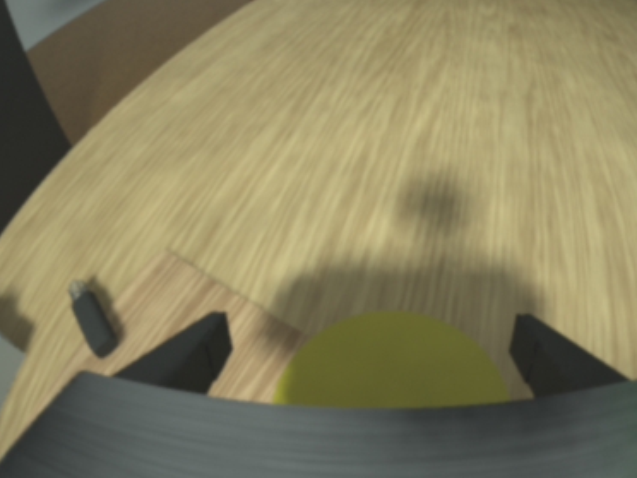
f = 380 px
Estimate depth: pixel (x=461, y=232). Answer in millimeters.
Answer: Approximately 206mm
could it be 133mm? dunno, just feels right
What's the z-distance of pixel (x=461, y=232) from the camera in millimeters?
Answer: Approximately 206mm
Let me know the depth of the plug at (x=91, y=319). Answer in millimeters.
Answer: Approximately 181mm
